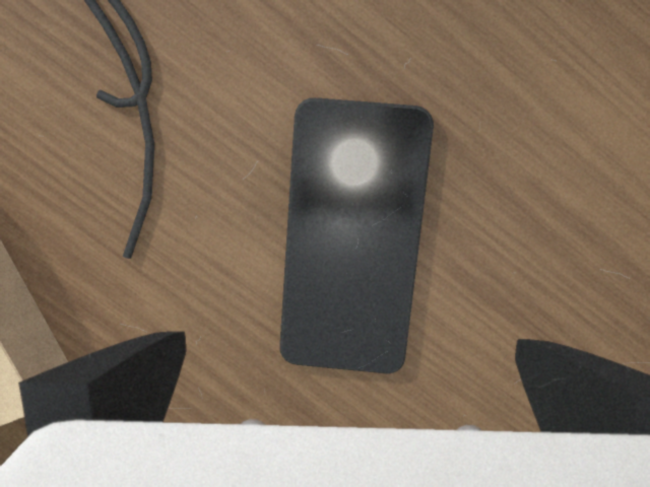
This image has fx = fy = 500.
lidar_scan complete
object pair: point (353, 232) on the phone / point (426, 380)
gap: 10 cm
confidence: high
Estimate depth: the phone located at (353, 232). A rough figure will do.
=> about 27 cm
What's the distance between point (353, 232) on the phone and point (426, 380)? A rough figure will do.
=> 10 cm
